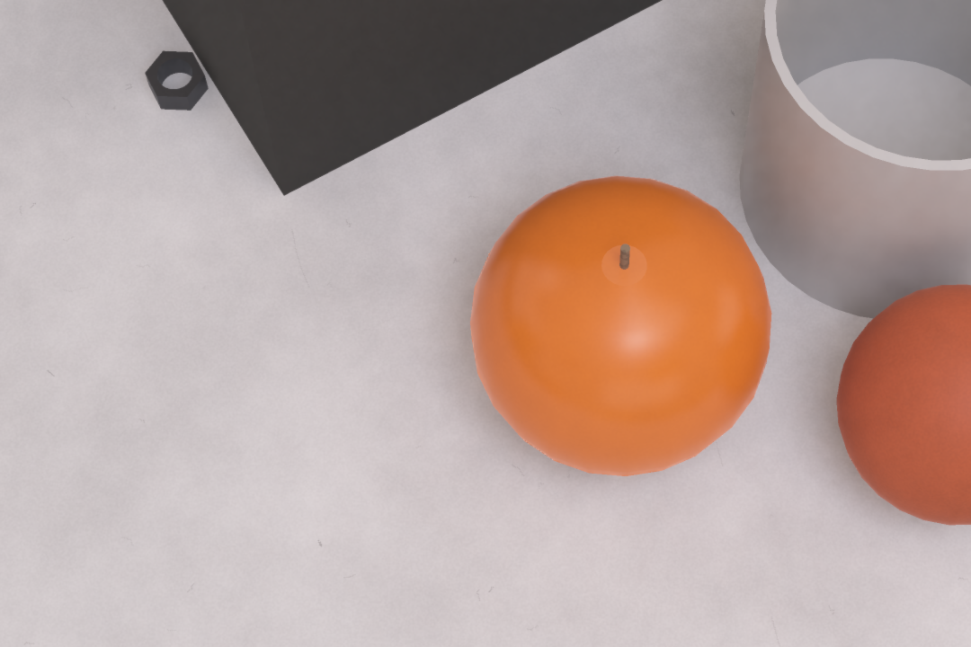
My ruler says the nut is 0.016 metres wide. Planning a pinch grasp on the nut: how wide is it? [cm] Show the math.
True span ≈ 1.6 cm (your figure)
No estimate is needed, so the answer is 1.6 cm.
